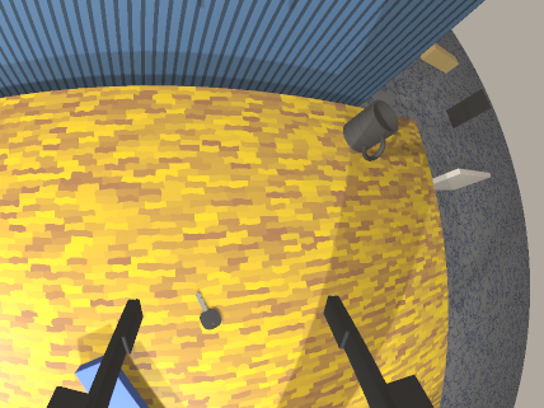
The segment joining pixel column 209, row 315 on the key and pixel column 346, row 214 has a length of 0.284 m.
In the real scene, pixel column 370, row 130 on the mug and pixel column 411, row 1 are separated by 0.322 m, point to point.
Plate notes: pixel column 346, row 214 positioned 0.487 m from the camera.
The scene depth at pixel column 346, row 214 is 0.487 m.
